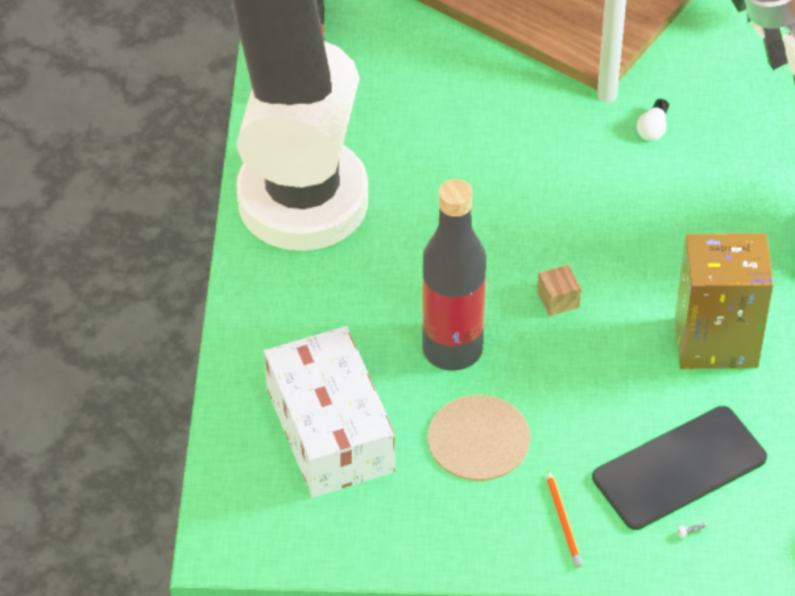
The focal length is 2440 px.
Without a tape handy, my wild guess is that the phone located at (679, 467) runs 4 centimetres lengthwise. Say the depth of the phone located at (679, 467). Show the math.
Actual size: about 15.7 cm
Opposite edges: (609, 502), (749, 431)
Size in pixels = sqrt((749 - 609)^2 + (502 - 431)^2) = 157 px
Distance from the camera = focal length * actual size / size in pixels = 2440 * 15.7 / 157 = 244.0 cm
